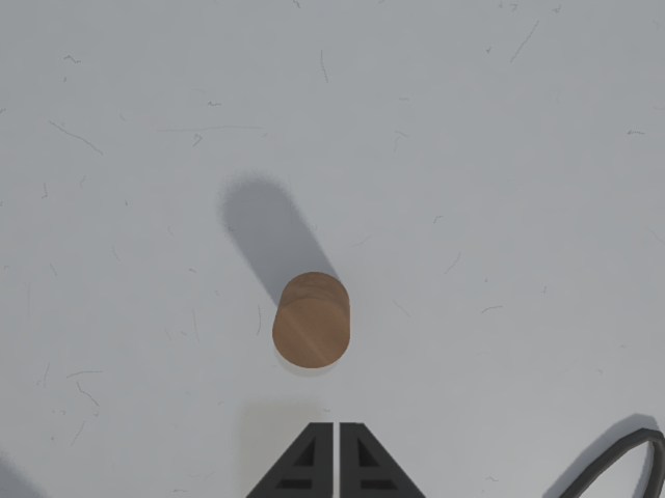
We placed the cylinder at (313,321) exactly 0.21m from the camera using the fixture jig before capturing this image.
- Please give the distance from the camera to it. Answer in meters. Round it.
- 0.21m.
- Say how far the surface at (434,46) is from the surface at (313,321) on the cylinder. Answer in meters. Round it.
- 0.11m.
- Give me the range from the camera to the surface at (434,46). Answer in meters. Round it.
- 0.2m.
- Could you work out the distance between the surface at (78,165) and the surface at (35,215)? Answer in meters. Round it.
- 0.03m.
